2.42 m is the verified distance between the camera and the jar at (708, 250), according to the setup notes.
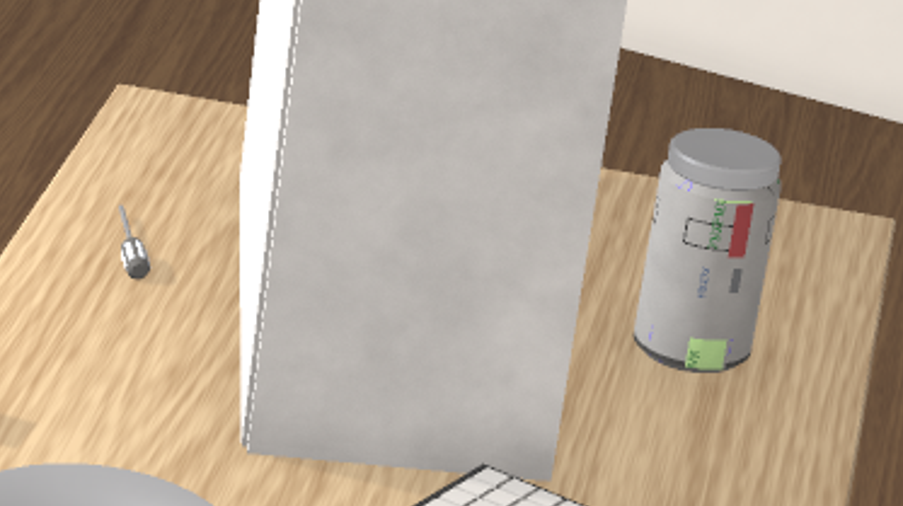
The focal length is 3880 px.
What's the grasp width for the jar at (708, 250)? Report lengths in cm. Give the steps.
Distance = 242.0 cm (as stated)
Opposite edges: (649, 240), (766, 260)
Size in pixels = sqrt((766 - 649)^2 + (260 - 240)^2) = 119 px
Actual size = distance * size in pixels / focal length = 242.0 * 119 / 3880 = 7.4 cm
